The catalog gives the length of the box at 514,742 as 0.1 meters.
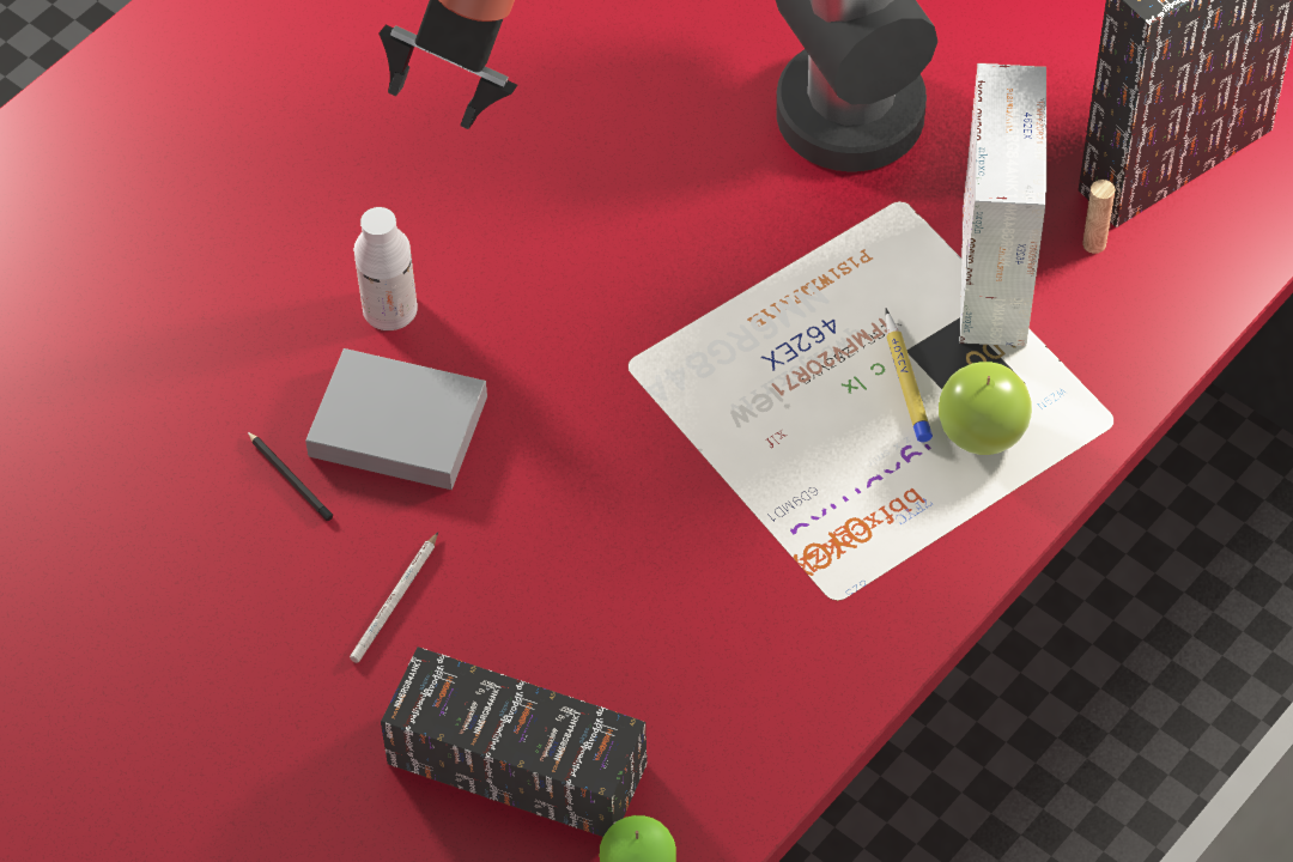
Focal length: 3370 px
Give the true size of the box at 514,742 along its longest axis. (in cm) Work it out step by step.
Actual size = 10.0 cm (your figure)
No estimate is needed, so the answer is 10.0 cm.
